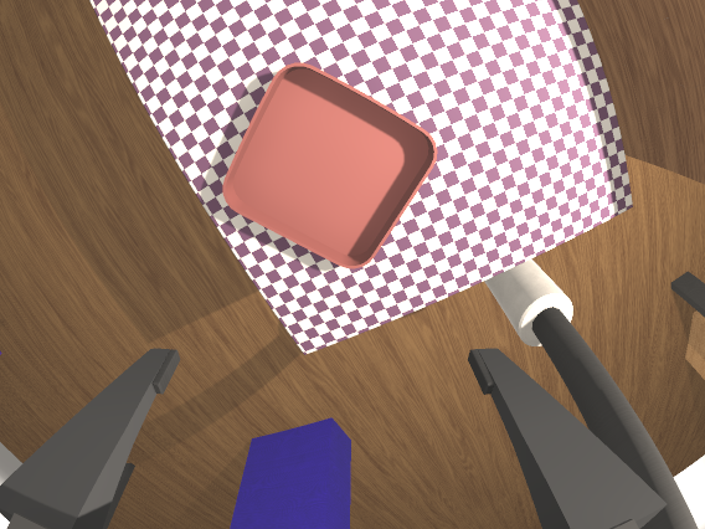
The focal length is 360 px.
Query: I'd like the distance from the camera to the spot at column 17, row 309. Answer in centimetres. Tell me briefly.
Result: The camera is separated from the spot at column 17, row 309 by 132 centimetres.
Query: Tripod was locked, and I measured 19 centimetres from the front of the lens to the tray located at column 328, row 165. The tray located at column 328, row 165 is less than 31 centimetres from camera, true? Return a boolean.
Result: True
